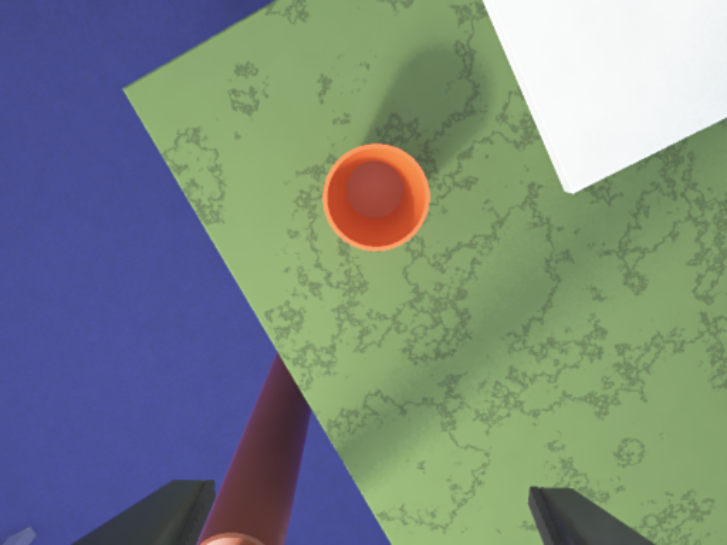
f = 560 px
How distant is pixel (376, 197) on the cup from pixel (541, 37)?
18.3 centimetres

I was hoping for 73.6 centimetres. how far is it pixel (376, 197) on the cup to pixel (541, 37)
18.3 centimetres

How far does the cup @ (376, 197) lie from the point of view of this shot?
48.6 centimetres

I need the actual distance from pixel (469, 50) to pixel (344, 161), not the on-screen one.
15.3 centimetres

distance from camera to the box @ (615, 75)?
44.6 centimetres

